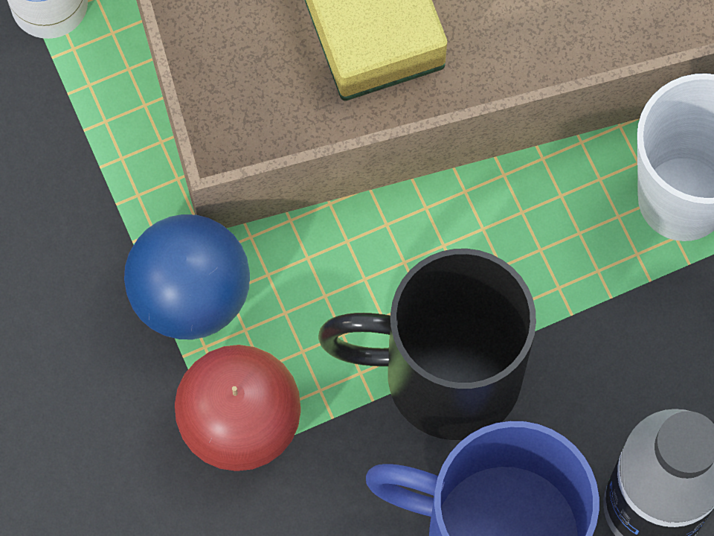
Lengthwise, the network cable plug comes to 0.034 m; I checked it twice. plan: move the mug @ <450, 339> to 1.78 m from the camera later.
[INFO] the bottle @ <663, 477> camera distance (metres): 1.23
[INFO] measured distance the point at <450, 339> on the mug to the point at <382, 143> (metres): 0.12
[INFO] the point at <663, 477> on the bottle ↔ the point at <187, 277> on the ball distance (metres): 0.27
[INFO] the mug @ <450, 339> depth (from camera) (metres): 1.37
